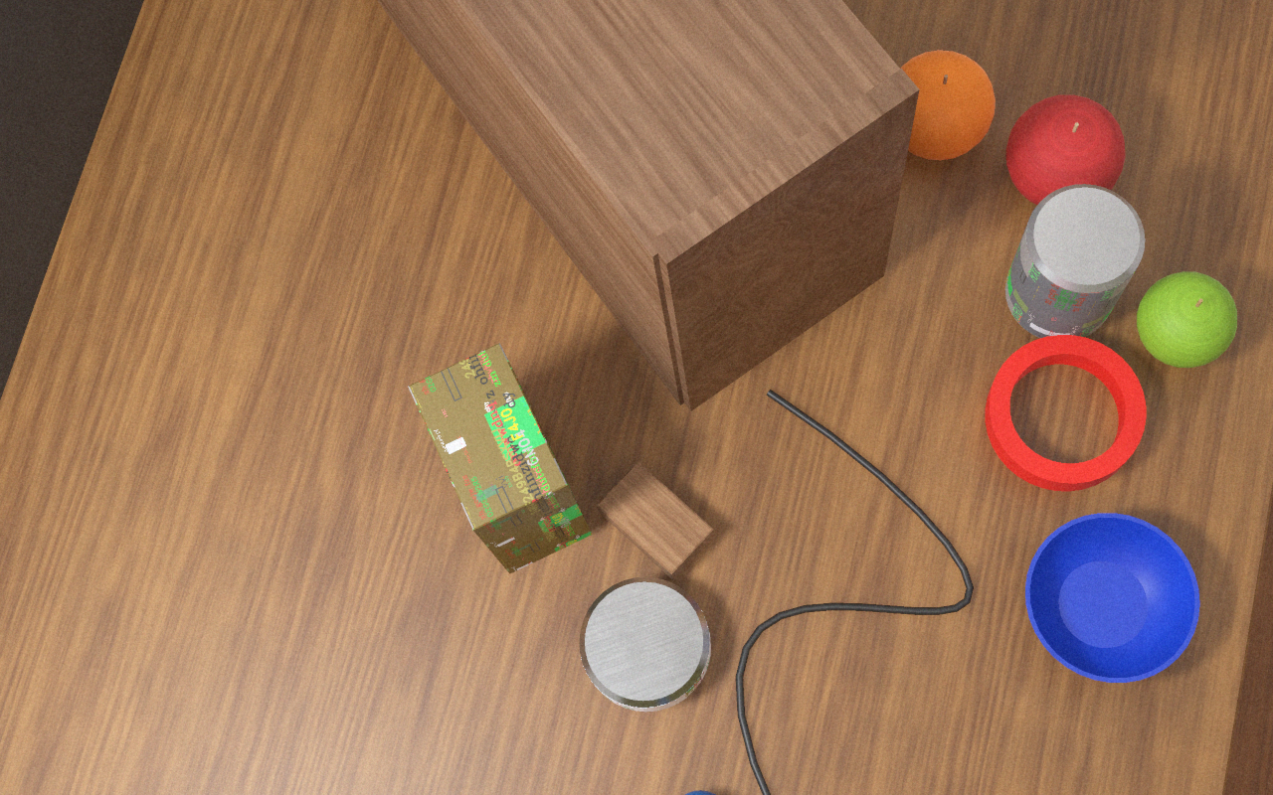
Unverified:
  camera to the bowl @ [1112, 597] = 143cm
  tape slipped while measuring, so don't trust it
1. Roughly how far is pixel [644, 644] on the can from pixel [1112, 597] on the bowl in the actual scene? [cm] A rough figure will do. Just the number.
31
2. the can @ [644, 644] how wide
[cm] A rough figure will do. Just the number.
9
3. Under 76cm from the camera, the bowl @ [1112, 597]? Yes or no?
no
